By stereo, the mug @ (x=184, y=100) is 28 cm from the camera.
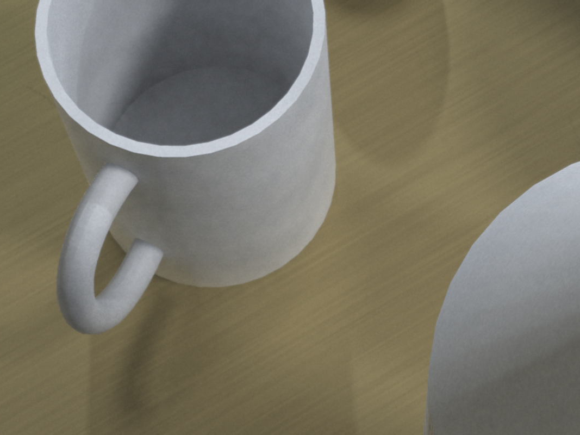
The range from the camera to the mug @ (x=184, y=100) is 28 cm.
